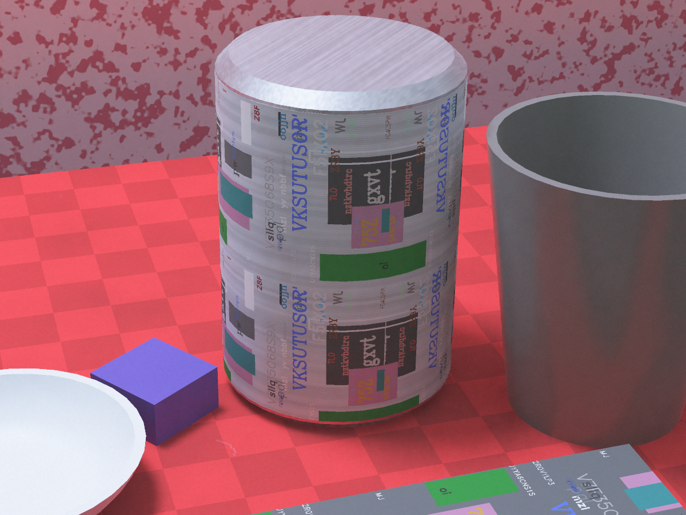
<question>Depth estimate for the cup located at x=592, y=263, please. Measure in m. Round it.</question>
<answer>0.39 m</answer>
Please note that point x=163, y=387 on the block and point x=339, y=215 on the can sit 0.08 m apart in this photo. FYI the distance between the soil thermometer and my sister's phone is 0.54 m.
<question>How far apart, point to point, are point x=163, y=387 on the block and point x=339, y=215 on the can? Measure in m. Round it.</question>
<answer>0.08 m</answer>
